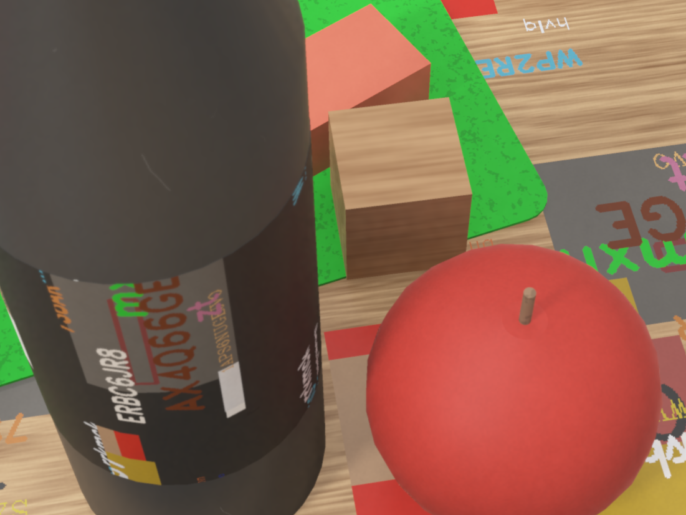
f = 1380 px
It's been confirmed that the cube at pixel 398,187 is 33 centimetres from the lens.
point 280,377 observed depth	26.3 centimetres.
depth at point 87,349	23.6 centimetres.
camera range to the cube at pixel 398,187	33 centimetres.
